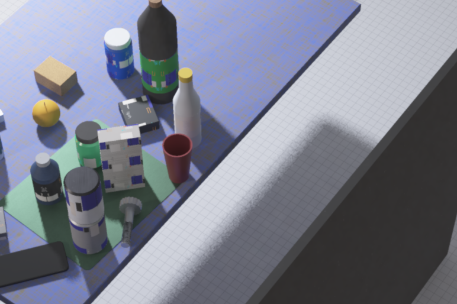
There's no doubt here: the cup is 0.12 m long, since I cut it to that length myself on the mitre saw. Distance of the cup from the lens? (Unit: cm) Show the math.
True size = 12.0 cm (as stated)
Endpoints: (177, 133), (177, 183)
Size in pixels = 183 - 133 = 50 px
Focal length ~ 1270 px
Distance from the camera = focal length * true size / size in pixels = 1270 * 12.0 / 50 = 304.8 cm
